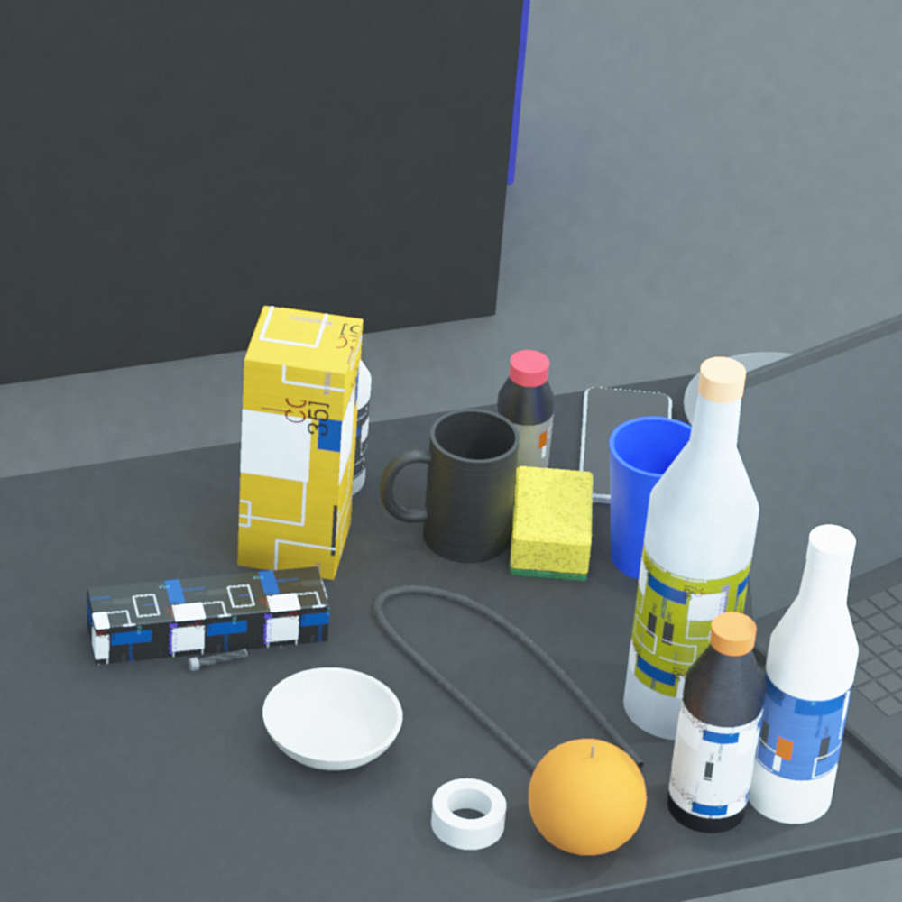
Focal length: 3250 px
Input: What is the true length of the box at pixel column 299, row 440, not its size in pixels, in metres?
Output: 0.2 meters.
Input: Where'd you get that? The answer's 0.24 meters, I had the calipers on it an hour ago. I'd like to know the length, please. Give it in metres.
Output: 0.24 meters.
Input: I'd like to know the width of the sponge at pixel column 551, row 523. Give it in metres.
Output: 0.07 meters.
